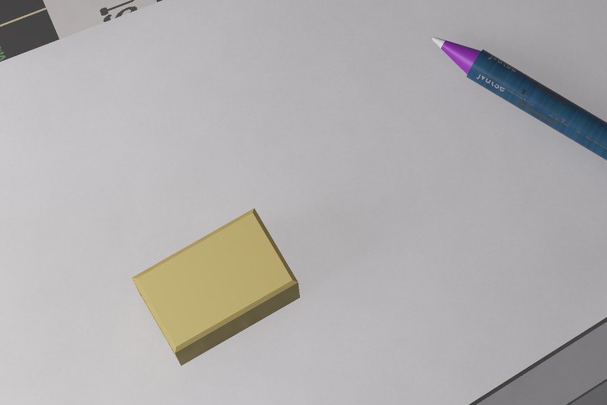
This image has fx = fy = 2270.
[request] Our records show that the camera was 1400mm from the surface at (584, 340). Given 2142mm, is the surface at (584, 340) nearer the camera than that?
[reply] yep
